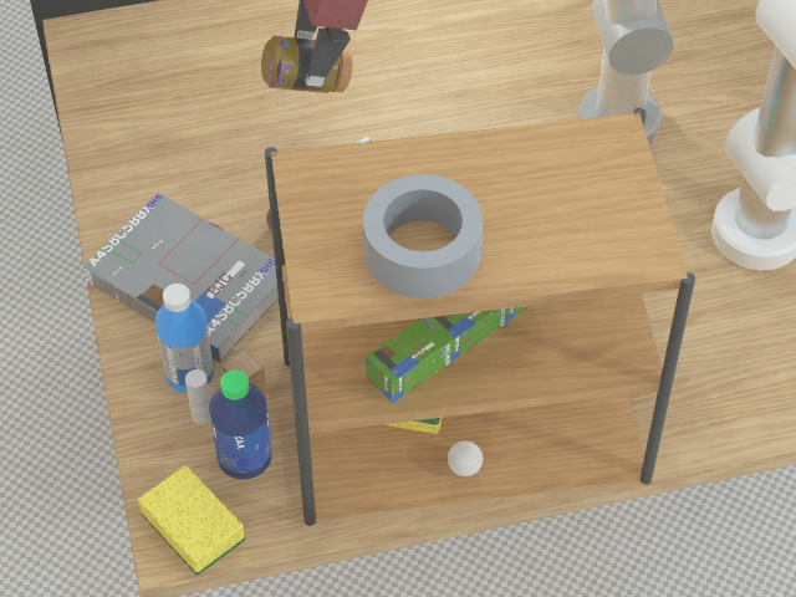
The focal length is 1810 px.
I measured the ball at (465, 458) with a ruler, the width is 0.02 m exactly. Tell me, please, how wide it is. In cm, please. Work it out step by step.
True size = 2.0 cm (as stated)
No estimate is needed, so the answer is 2.0 cm.
